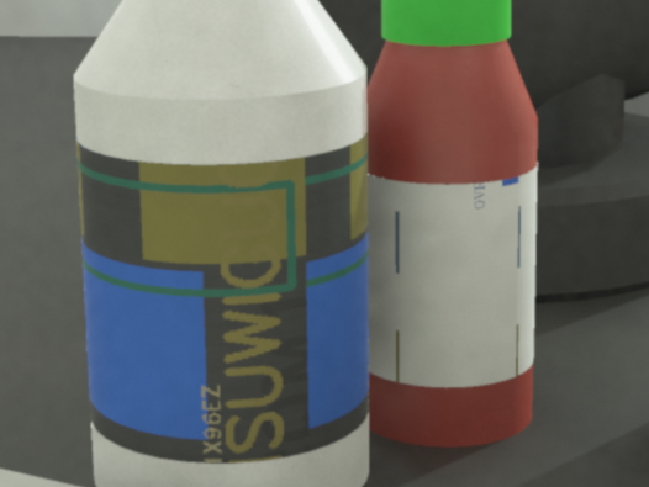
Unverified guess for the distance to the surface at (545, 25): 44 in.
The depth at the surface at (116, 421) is 14 in.
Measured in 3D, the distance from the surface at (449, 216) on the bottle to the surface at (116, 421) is 3 in.
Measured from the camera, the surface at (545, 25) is 19 in away.
